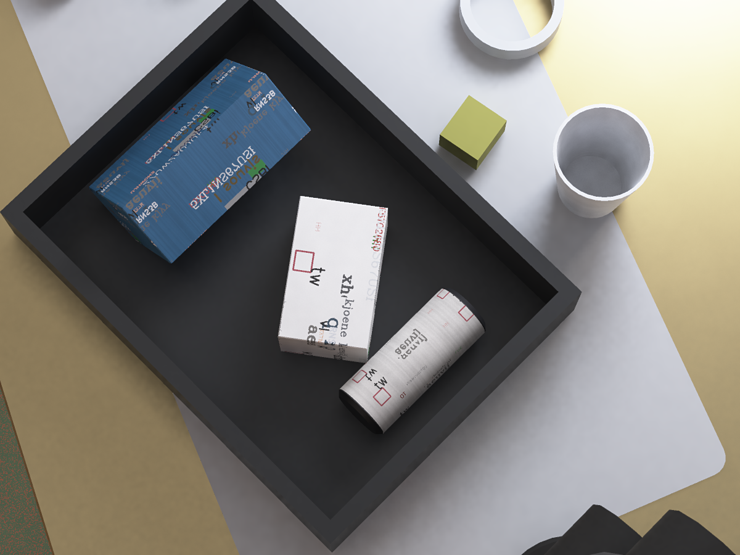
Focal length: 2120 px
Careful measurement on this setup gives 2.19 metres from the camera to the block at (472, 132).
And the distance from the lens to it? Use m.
2.19
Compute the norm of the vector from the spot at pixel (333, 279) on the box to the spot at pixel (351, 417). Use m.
0.15
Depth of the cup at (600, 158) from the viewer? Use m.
2.22
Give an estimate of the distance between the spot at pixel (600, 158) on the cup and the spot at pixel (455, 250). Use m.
0.18
